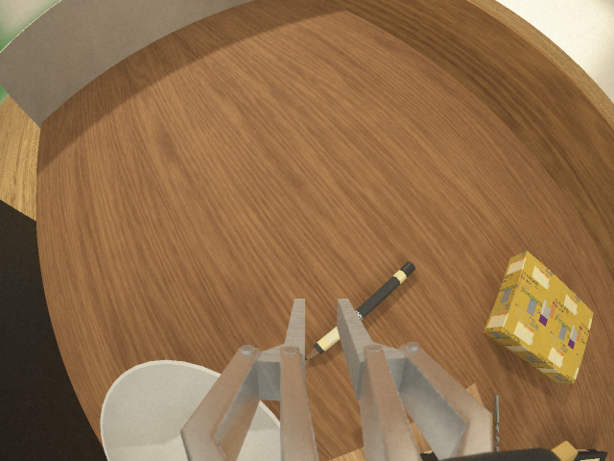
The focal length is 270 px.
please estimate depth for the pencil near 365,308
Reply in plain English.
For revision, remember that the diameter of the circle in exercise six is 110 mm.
The camera sees the pencil near 365,308 at a depth of 222 mm.

